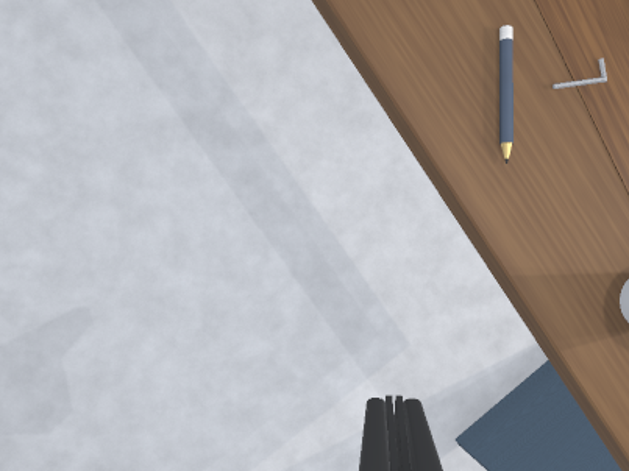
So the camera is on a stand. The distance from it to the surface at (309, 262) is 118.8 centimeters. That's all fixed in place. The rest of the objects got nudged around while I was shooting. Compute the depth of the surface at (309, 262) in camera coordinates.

118.8 centimeters

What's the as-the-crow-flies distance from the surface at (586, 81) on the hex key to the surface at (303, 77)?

86.2 centimeters

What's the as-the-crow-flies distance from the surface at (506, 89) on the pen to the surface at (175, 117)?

89.7 centimeters

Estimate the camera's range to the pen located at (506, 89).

39.1 centimeters

